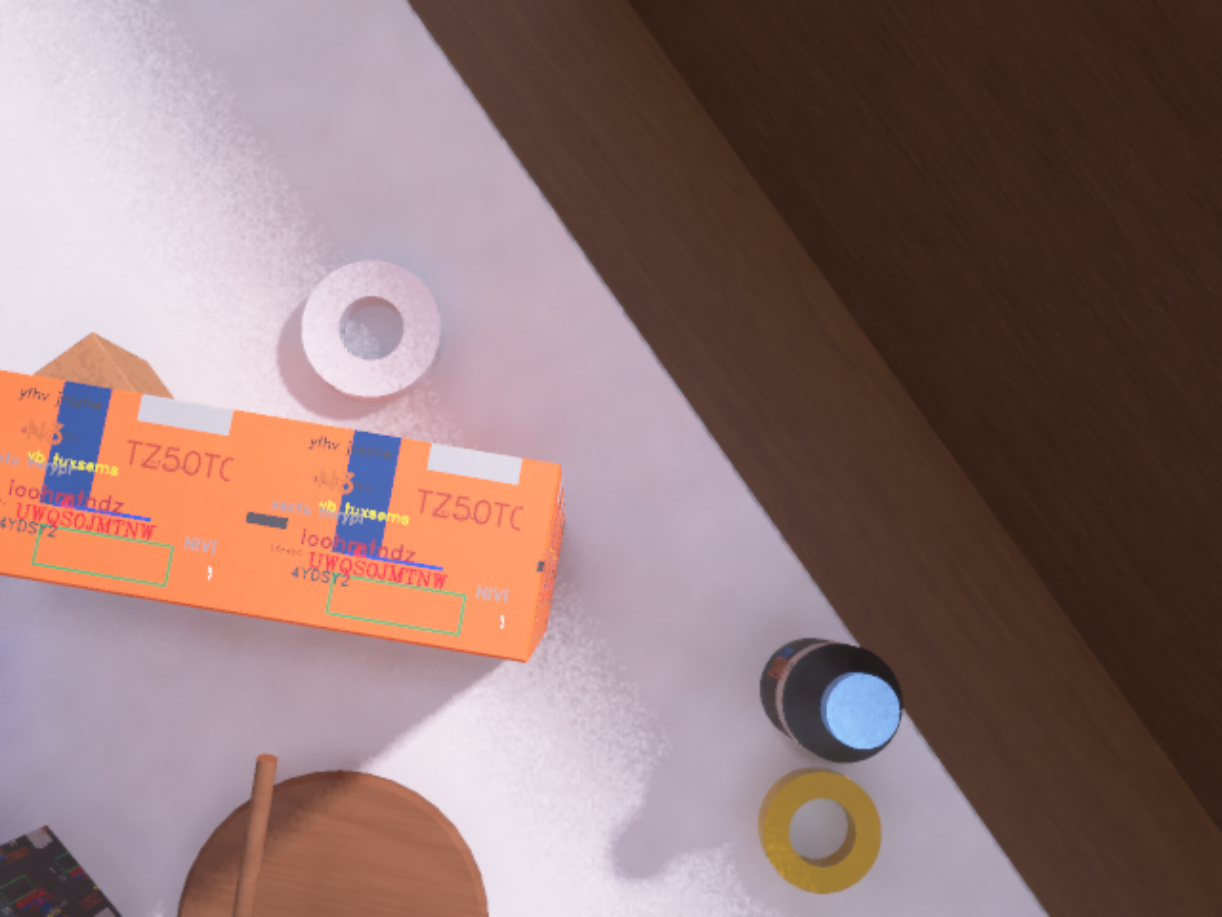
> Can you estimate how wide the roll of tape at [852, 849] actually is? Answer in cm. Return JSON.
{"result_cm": 5.9}
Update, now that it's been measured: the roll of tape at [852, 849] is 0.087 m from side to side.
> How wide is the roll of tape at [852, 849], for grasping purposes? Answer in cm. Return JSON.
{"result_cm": 8.7}
